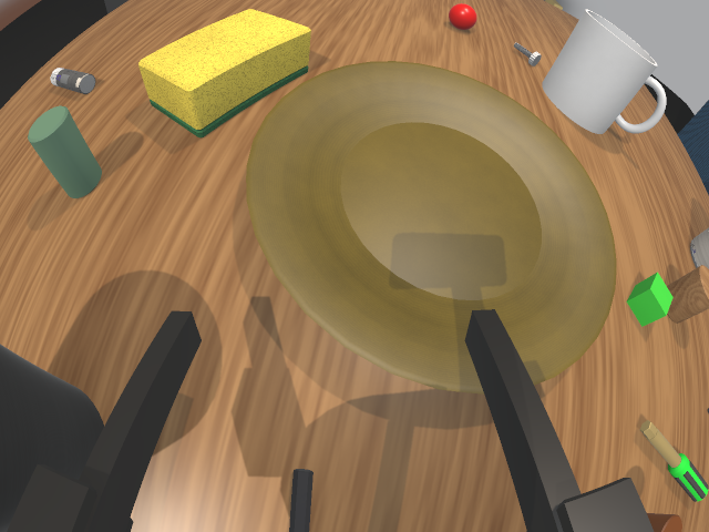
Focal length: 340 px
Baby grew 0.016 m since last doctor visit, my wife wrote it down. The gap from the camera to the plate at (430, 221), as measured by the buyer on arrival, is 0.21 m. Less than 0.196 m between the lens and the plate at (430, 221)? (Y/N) N.
